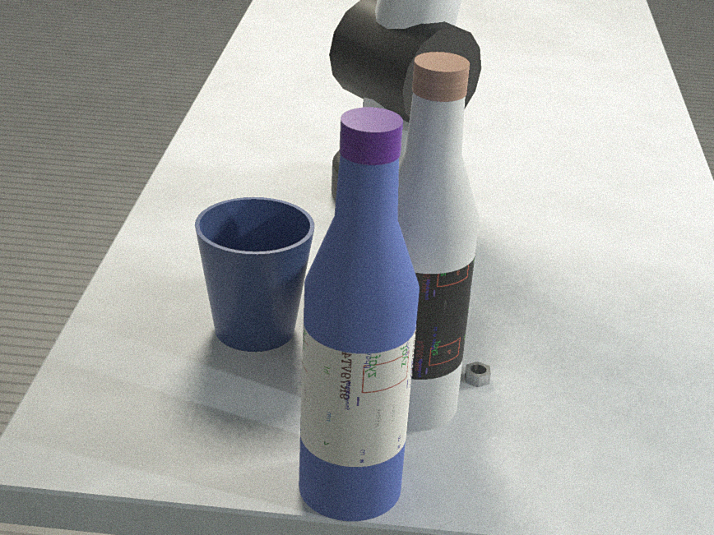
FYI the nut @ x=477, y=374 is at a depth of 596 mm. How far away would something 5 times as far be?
2980 mm
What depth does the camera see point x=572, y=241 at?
739 mm
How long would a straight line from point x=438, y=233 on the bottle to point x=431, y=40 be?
216 mm
